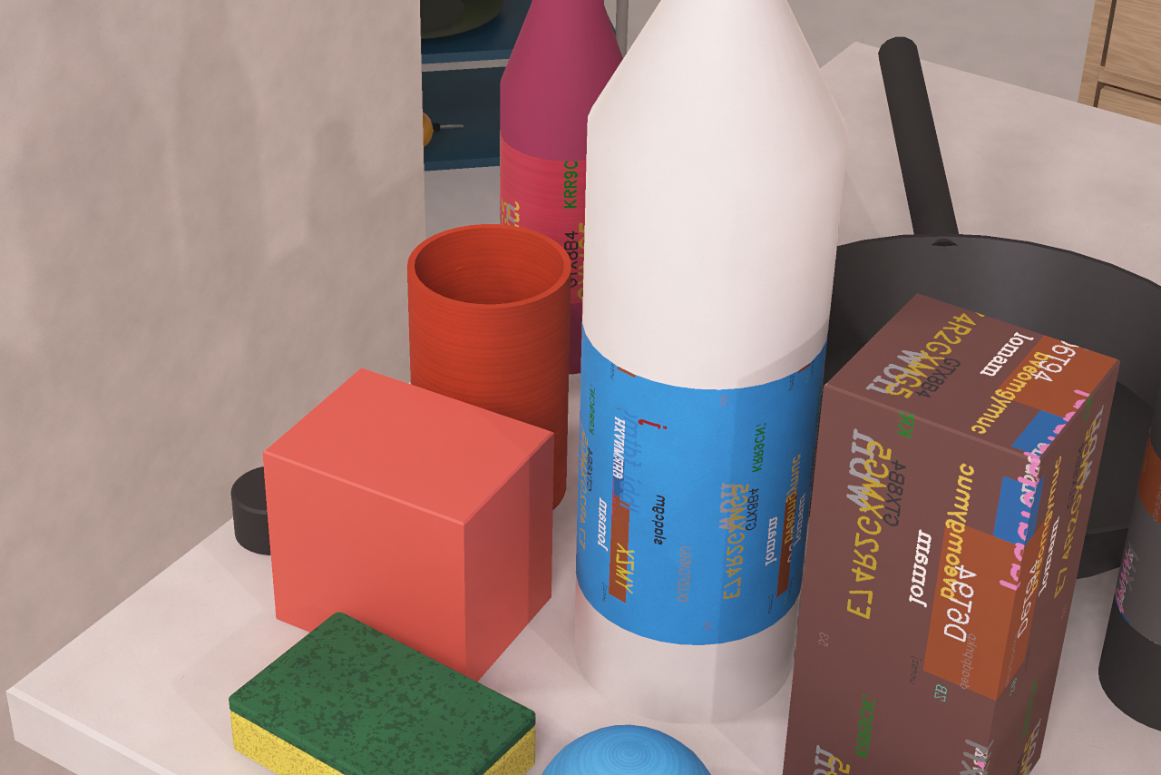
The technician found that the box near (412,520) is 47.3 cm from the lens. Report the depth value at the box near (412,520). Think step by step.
Depth = 47.3 cm (as stated)
There's nothing to calculate: the depth is 47.3 cm.
